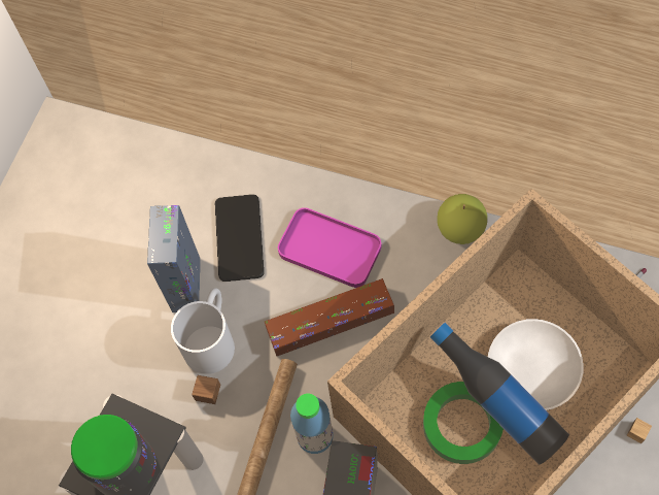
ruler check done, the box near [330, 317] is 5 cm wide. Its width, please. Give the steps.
Real span ≈ 5.0 cm (your figure)
So the width is 5.0 cm.
